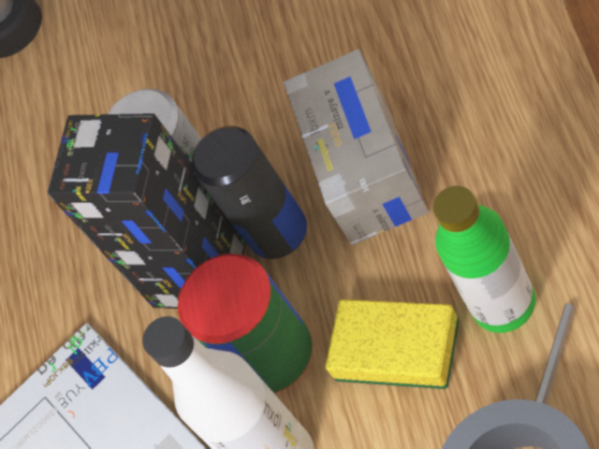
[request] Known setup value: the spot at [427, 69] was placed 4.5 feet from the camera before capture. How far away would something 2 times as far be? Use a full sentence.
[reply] That would be 9 feet.
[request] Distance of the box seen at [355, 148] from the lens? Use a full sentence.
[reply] The box seen at [355, 148] is at a depth of 4.2 feet.
